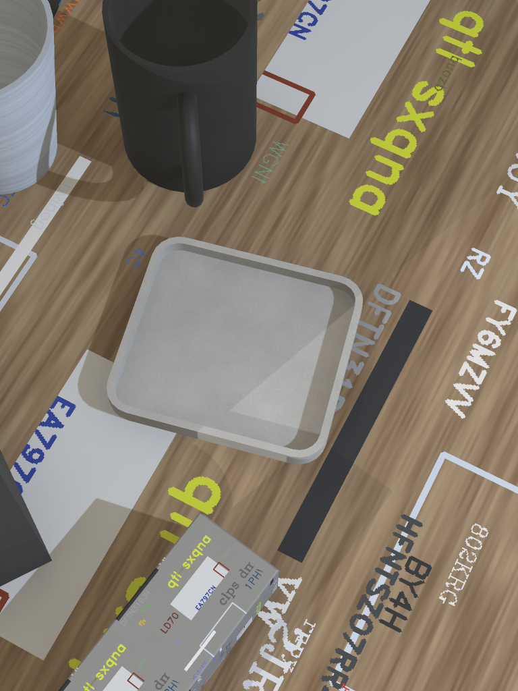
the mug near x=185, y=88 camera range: 60cm.
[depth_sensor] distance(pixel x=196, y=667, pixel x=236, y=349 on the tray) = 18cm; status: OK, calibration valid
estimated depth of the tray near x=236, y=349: 67cm.
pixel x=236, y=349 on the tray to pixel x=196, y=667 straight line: 18cm.
